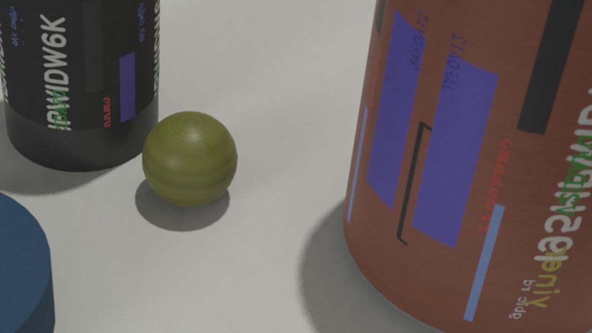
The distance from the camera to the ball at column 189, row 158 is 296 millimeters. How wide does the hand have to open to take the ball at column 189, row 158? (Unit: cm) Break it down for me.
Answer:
Distance: about 29.6 cm (from the question)
Endpoints: (142, 158), (237, 158)
Size in pixels = 237 - 142 = 95 px
Focal length: about 1100 px
Real size = distance * size in pixels / focal length = 29.6 * 95 / 1100 = 2.6 cm
